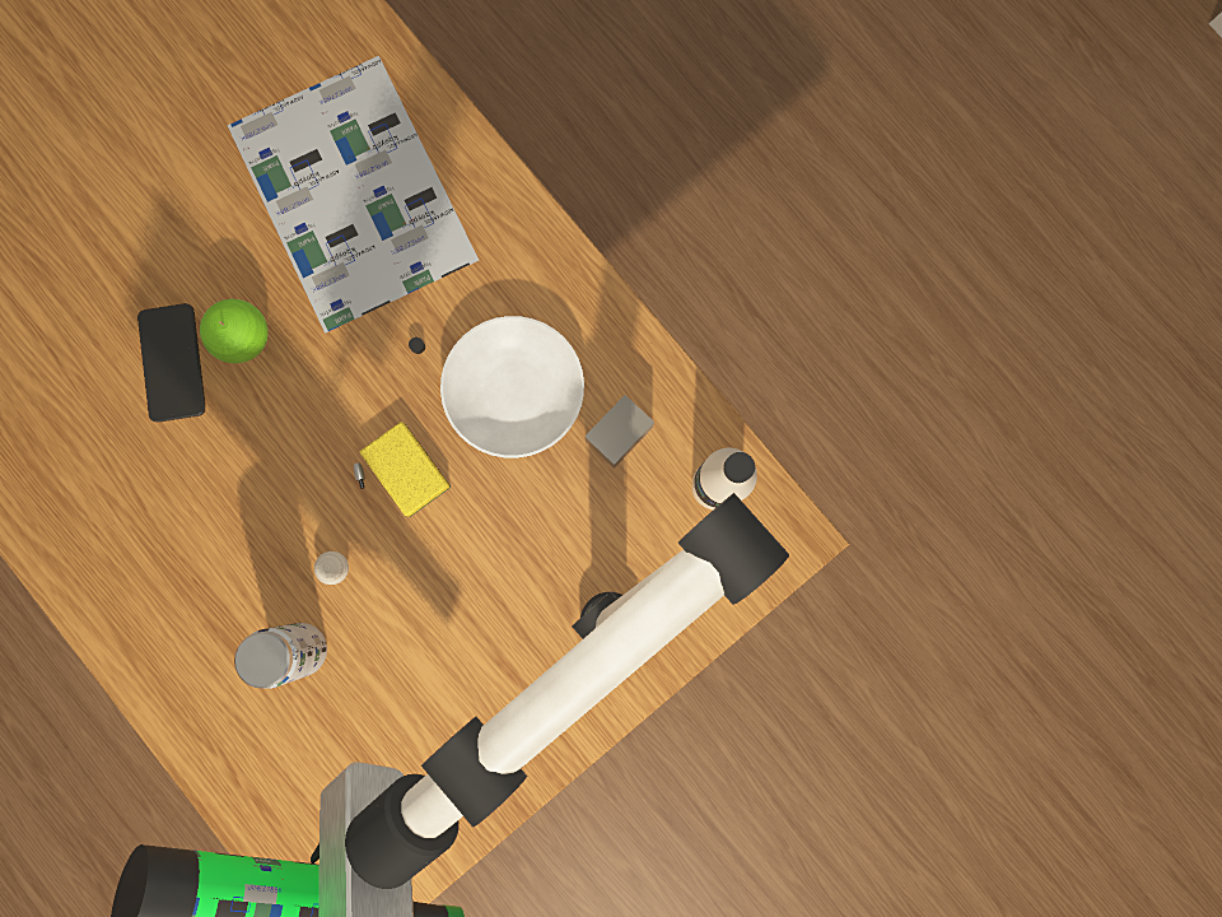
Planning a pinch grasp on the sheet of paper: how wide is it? Roughly 0.209 metres.
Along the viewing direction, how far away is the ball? About 1.213 metres from the camera.
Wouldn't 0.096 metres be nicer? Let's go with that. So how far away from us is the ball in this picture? 1.213 metres from the camera.
